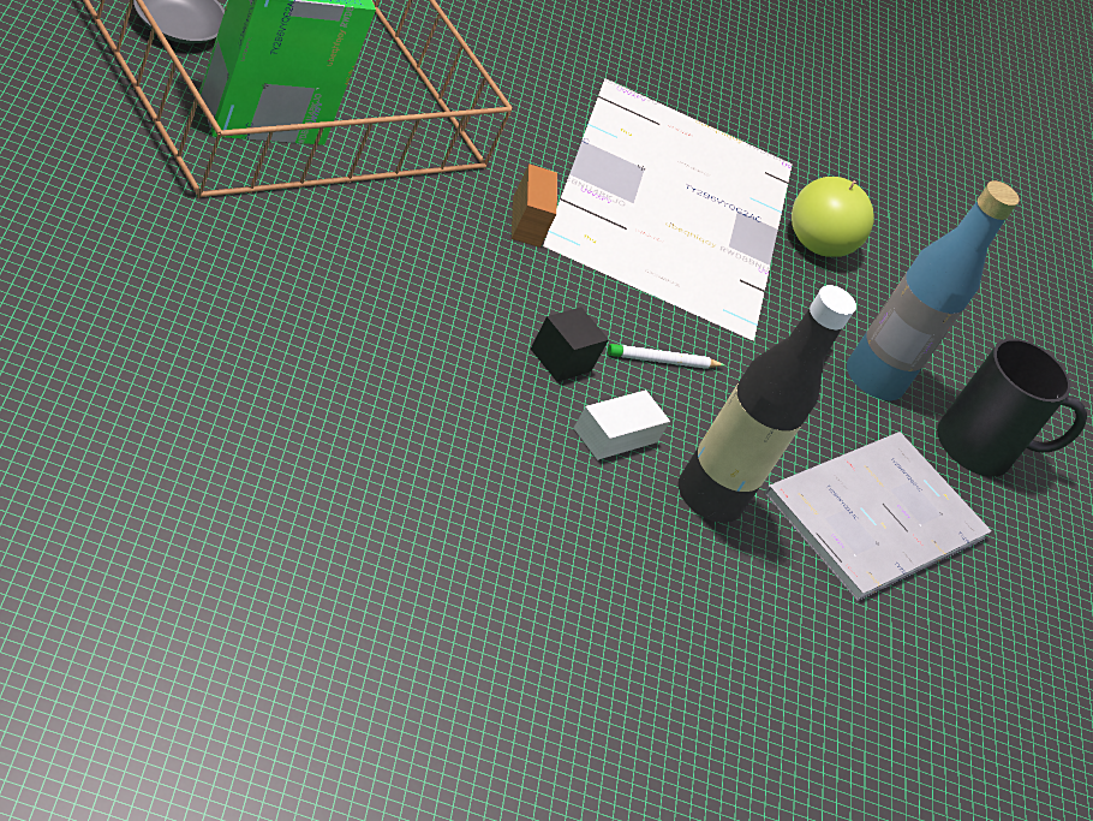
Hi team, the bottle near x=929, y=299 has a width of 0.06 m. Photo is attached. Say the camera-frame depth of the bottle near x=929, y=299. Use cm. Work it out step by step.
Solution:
Actual span = 6.0 cm (your figure)
Opposite edges: (908, 269), (963, 307)
Span in the image = √((963 - 908)² + (307 - 269)²) = 67 px
Focal length ≈ 1990 px
Depth = focal length × actual span / span in the image = 1990 × 6.0 / 67 = 178.2 cm
